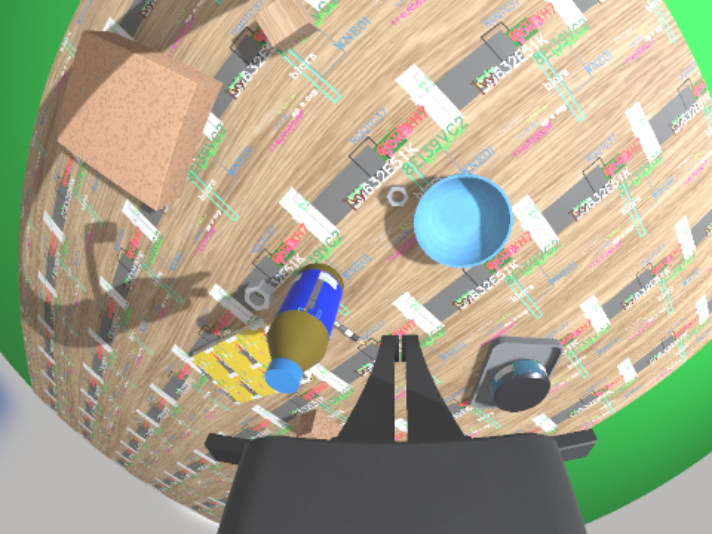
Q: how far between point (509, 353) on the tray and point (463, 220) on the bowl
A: 0.207 meters
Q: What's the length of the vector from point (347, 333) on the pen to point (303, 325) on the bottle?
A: 0.137 meters
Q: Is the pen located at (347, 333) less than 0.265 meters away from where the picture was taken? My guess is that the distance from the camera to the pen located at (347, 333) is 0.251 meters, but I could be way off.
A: No
